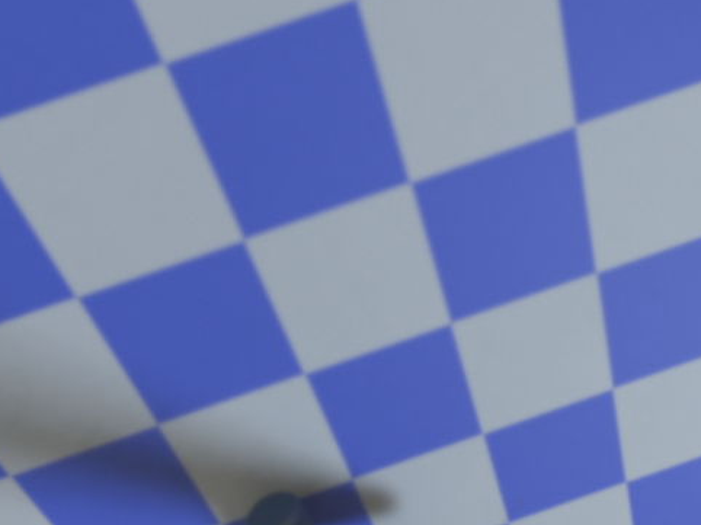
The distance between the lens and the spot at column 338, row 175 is 79 millimetres.
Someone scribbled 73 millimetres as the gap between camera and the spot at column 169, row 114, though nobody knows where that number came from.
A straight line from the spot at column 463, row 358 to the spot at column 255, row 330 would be 32 millimetres long.
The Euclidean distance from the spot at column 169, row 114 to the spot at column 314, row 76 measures 18 millimetres.
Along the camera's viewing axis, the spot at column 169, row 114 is 74 millimetres out.
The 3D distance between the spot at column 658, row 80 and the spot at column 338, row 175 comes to 43 millimetres.
